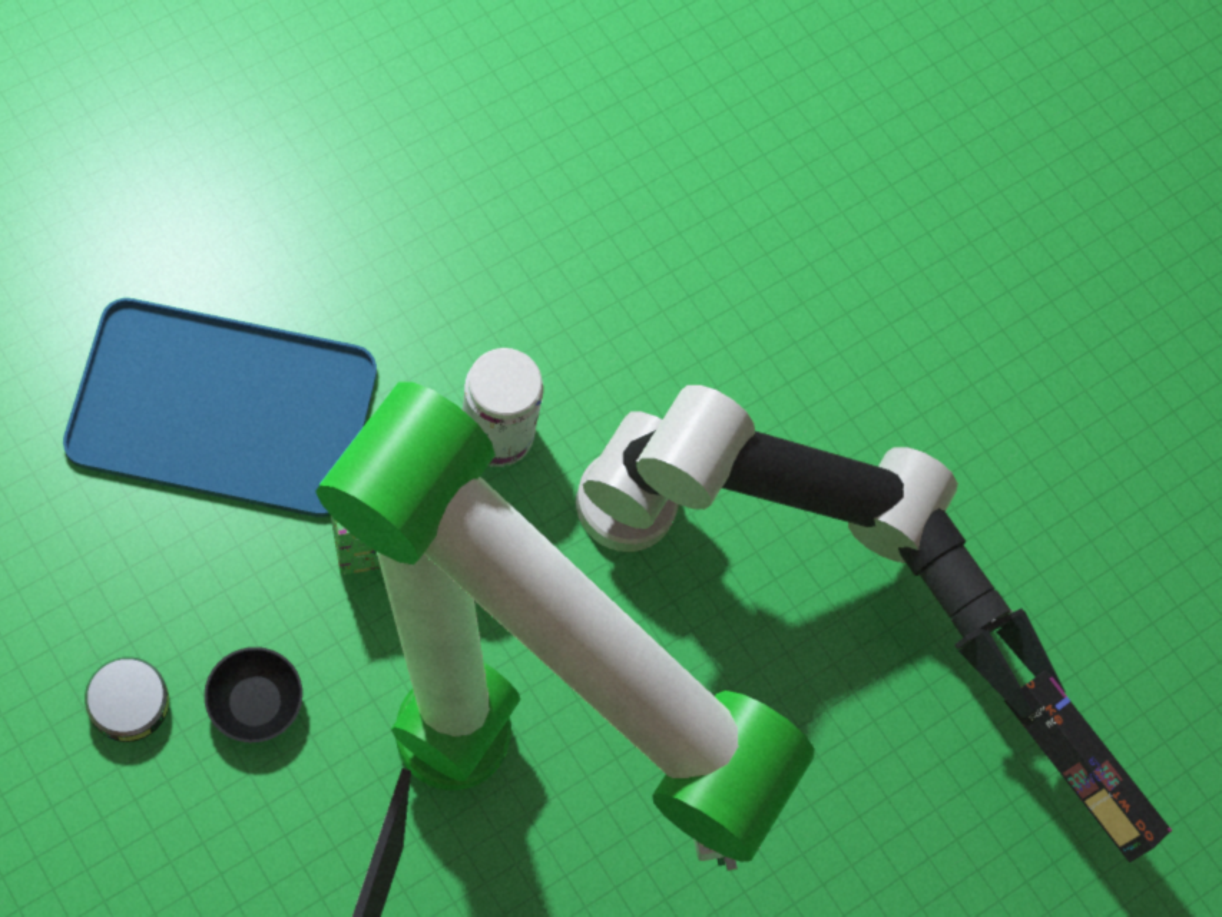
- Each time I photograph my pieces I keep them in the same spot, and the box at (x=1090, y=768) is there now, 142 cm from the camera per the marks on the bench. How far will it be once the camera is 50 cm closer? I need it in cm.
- 92 cm
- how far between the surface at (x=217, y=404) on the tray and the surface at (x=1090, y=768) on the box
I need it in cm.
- Approximately 76 cm
